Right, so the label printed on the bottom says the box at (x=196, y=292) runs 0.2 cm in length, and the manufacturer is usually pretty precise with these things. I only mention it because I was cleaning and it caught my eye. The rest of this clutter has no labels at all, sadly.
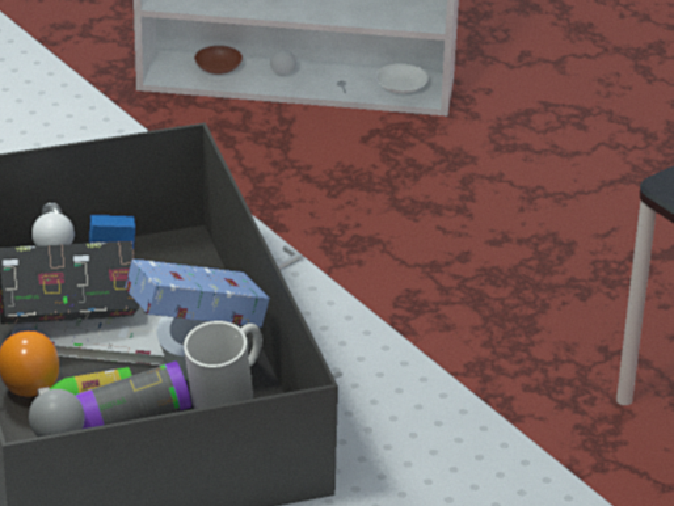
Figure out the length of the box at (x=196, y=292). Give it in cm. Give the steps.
0.2 cm can't be right, so I'll go by the picture.
Depth ≈ 295.4 cm
Opposite edges: (126, 285), (268, 302)
Apparent span = sqrt((268 - 126)^2 + (302 - 285)^2) = 143 px
Focal length ≈ 2370 px
Real span = depth * apparent span / focal length = 295.4 * 143 / 2370 = 17.8 cm
